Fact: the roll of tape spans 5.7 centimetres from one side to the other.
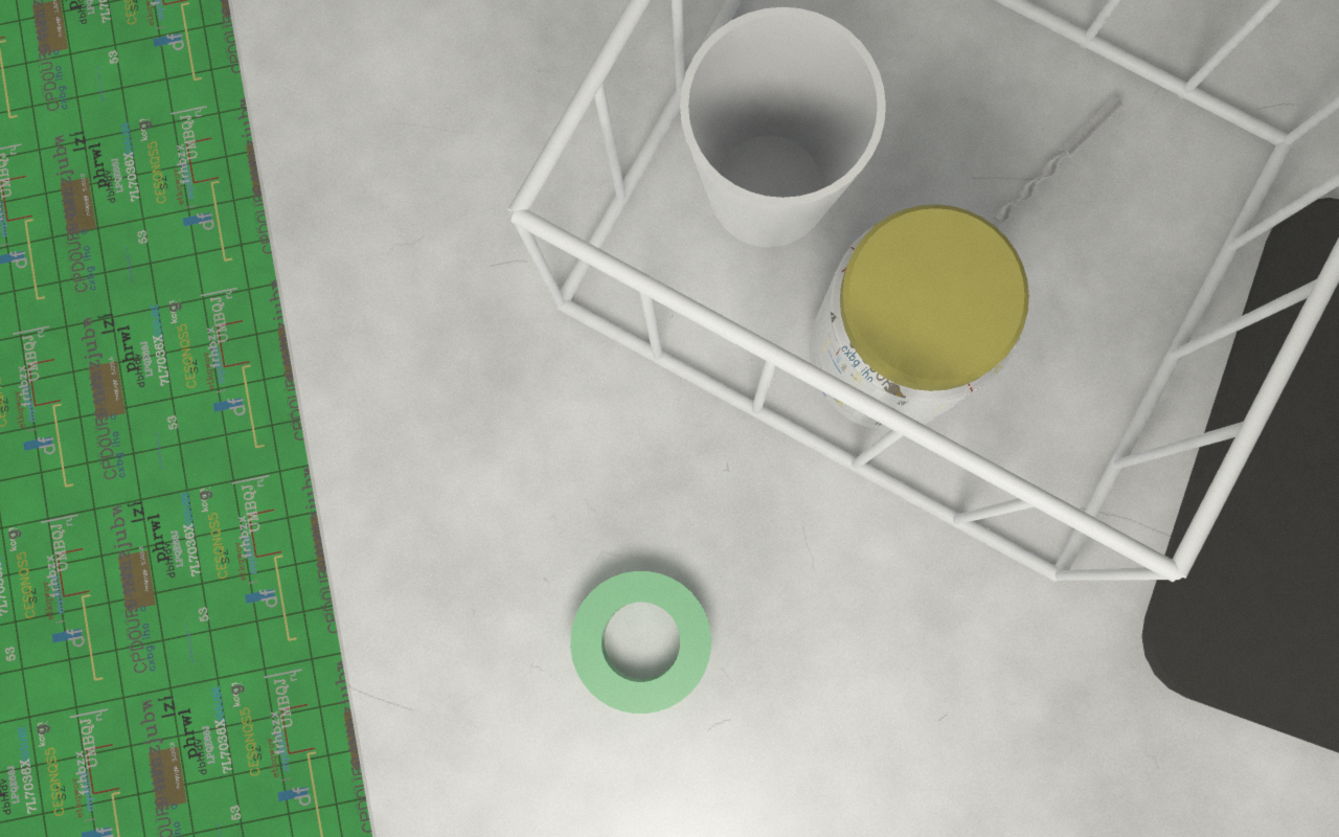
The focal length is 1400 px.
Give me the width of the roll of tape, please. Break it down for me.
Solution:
True size ≈ 5.7 cm (given)
Answer: 5.7 cm
